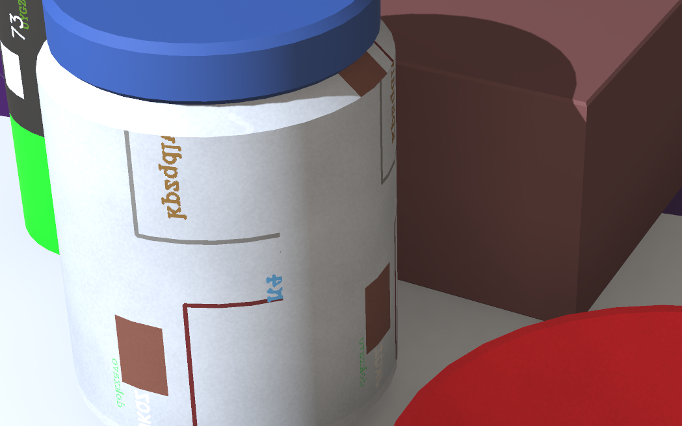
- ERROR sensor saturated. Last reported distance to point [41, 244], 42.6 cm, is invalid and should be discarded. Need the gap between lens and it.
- 52 cm
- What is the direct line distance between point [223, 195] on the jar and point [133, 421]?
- 7.4 cm
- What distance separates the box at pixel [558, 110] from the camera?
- 44.4 cm
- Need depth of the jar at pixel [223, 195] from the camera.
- 38.5 cm
